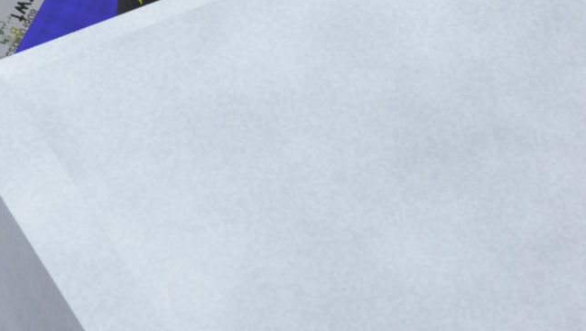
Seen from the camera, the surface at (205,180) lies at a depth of 397 mm.
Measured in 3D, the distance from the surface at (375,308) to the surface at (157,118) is 49 mm.
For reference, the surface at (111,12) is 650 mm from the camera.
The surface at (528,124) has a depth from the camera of 409 mm.
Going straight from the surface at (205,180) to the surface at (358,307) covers 33 mm.
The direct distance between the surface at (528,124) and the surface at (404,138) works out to 21 mm.
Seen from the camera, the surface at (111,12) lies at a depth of 650 mm.
